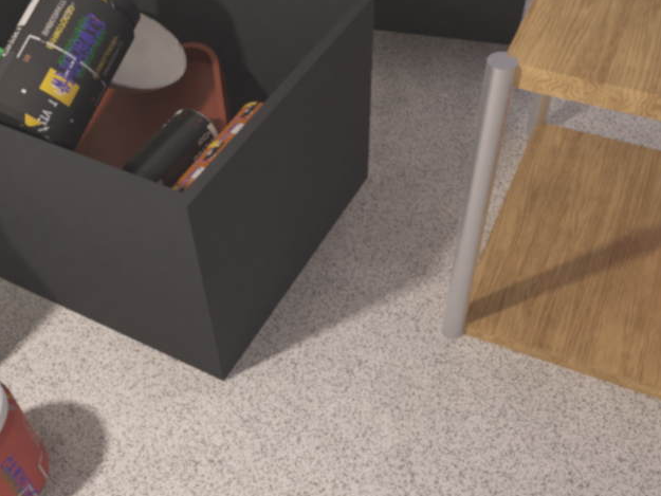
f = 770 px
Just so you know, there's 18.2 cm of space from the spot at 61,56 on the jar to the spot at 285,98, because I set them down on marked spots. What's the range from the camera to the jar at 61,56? 60.9 cm.
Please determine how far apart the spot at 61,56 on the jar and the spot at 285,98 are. It's 18.2 cm.
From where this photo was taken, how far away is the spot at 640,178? Depth: 82.7 cm.
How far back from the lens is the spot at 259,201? 62.3 cm.
